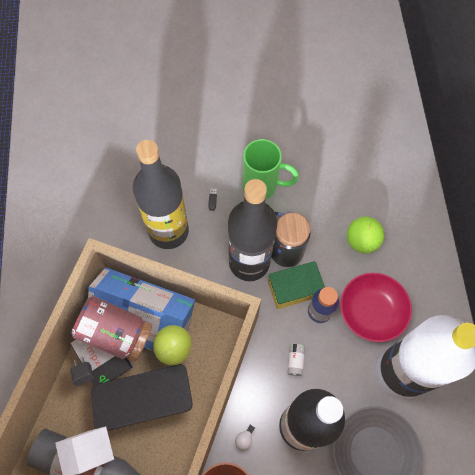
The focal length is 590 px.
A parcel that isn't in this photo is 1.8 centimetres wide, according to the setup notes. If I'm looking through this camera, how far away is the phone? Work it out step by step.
Actual size: about 7.4 cm
Edges: (134, 375), (145, 421)
Size in the image = sqrt((145 - 134)^2 + (421 - 375)^2) = 47 px
Depth = focal length * actual size / size in the image = 590 * 7.4 / 47 = 92.9 cm
